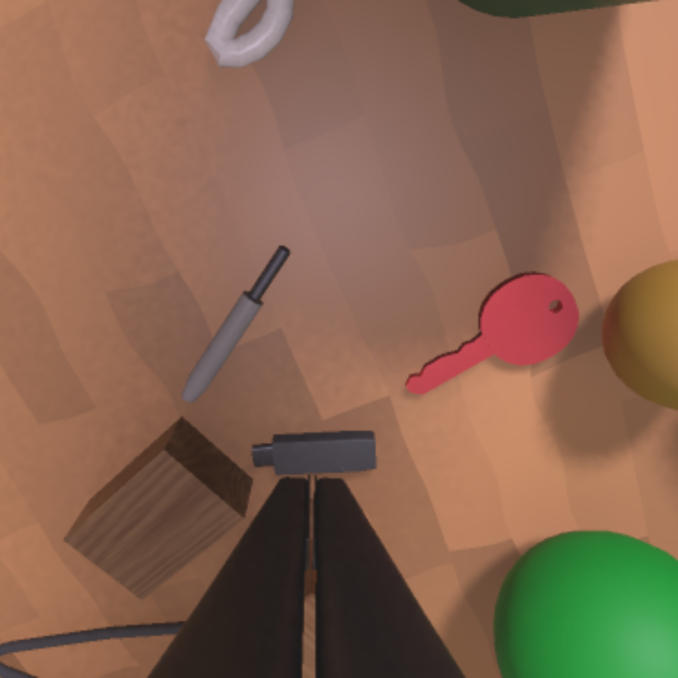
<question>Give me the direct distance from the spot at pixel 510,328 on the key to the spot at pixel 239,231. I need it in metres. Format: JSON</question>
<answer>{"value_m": 0.085}</answer>
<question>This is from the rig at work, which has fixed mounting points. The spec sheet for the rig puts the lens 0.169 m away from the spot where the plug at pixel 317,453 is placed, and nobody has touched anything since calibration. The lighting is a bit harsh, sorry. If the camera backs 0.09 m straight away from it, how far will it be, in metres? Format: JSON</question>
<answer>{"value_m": 0.259}</answer>
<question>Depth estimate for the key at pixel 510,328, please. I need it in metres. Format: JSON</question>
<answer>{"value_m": 0.158}</answer>
